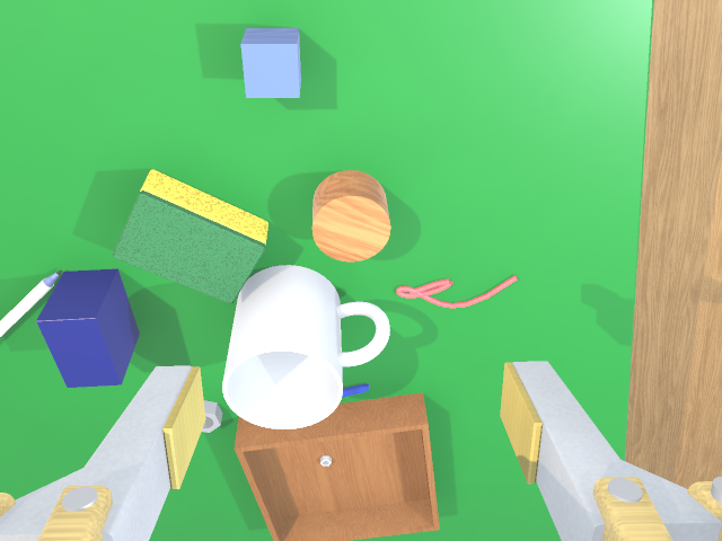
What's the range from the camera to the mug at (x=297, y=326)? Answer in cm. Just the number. 39.9
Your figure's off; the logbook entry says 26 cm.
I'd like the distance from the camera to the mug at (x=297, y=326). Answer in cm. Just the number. 26
